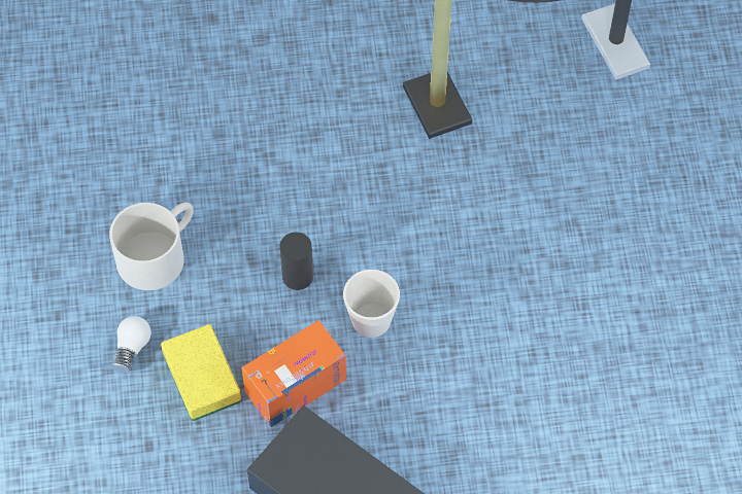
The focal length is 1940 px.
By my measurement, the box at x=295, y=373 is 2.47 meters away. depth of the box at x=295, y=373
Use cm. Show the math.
Distance ≈ 247.0 cm (given)
So the depth is 247.0 cm.
